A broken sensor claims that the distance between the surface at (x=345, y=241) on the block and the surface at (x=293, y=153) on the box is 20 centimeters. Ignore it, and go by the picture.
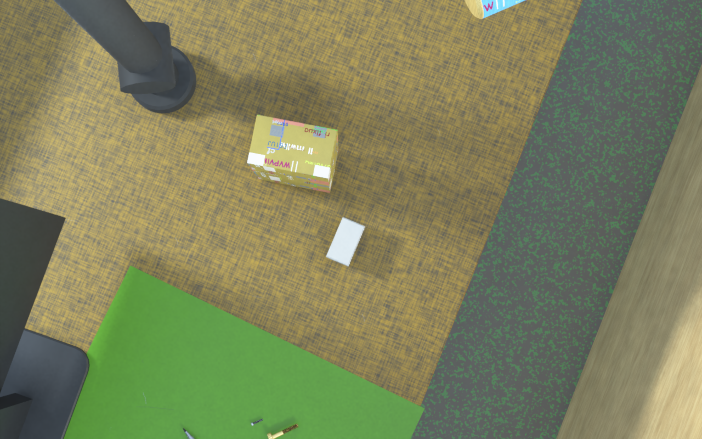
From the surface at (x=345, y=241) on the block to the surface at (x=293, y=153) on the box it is 18 centimeters.
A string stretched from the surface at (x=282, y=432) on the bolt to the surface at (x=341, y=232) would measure 27 centimeters.
